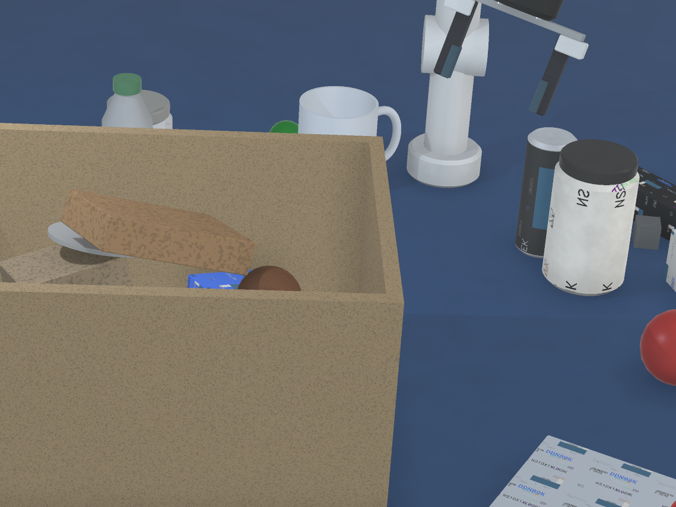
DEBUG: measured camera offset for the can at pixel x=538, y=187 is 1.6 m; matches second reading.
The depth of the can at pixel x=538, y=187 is 1.6 m.
